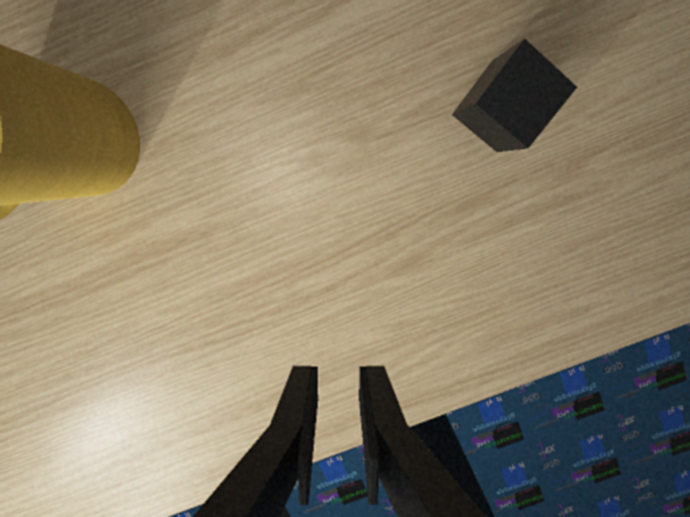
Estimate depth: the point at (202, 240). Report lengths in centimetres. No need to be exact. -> 24
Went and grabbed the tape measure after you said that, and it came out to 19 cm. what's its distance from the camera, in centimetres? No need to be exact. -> 19
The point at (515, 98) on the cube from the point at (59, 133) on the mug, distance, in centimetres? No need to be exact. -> 17
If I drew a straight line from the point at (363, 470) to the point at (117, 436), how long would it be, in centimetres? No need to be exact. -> 97
